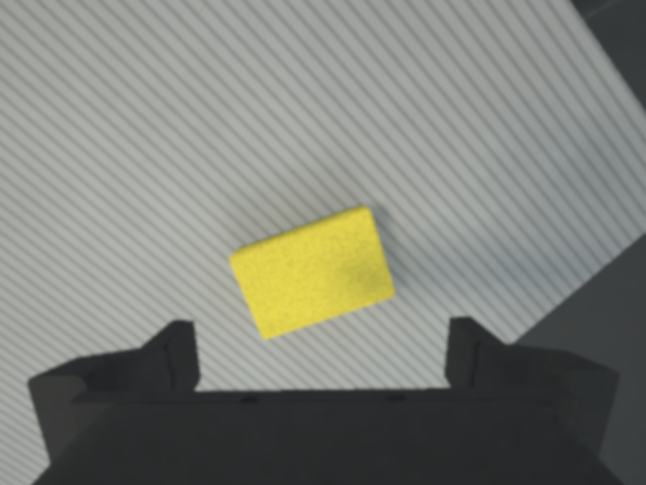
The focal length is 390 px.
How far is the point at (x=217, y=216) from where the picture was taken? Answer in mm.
Close to 298 mm.

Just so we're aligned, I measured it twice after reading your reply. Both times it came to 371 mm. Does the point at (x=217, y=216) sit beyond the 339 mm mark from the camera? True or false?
True

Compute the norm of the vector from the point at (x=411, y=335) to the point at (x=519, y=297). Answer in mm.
115 mm

